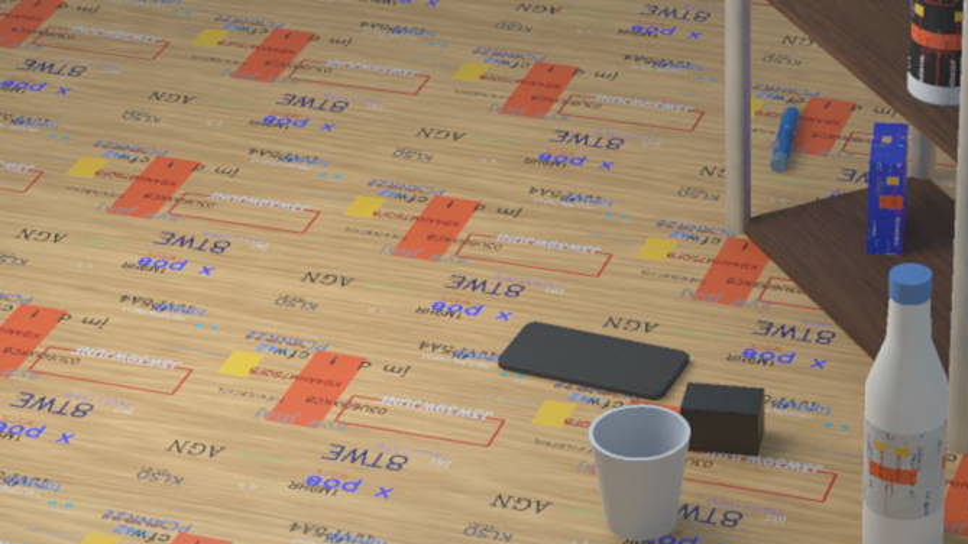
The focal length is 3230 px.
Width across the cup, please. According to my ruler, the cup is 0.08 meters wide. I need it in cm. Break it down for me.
Real span ≈ 8.0 cm (as stated)
No estimate is needed, so the answer is 8.0 cm.
